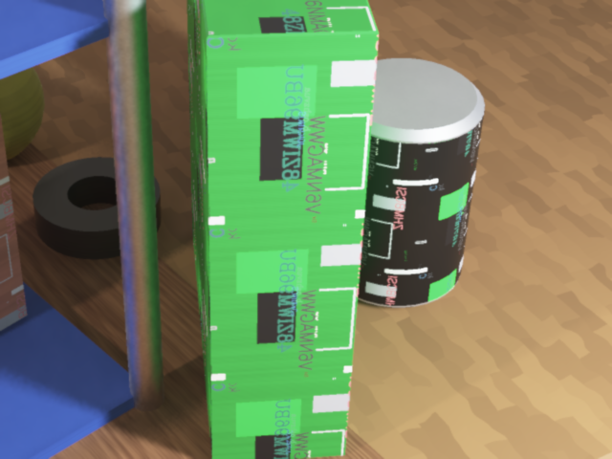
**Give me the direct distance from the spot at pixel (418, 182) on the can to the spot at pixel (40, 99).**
0.244 m

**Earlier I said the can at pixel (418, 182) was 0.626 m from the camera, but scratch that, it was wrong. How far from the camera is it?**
0.601 m

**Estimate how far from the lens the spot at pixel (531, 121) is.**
0.801 m

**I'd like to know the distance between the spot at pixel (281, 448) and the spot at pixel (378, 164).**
0.14 m

